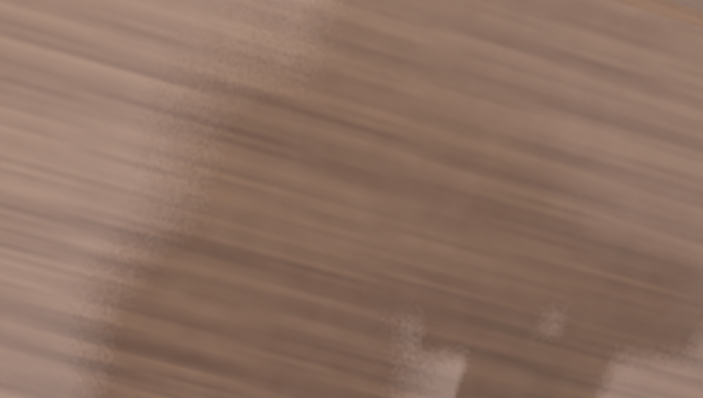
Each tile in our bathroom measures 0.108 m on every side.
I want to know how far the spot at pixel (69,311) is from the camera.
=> 0.168 m.
